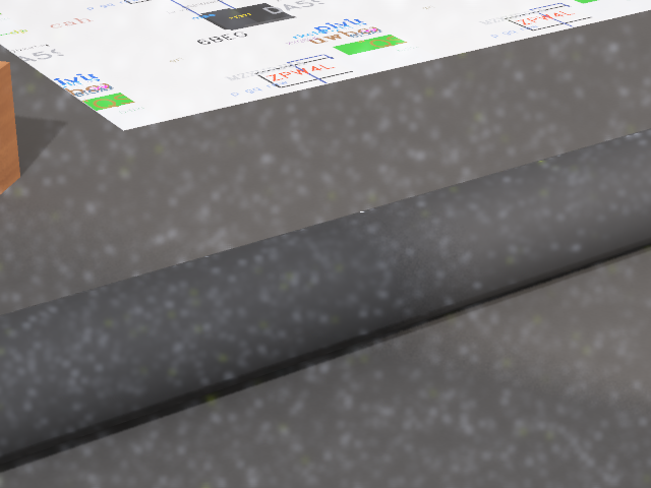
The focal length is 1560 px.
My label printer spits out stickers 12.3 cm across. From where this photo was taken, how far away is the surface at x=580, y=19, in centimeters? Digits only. 49.8
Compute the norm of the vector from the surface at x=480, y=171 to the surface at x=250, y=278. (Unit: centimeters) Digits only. 11.9
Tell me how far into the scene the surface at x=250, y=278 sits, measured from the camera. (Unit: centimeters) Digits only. 28.7
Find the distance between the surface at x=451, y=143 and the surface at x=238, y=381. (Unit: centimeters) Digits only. 13.5
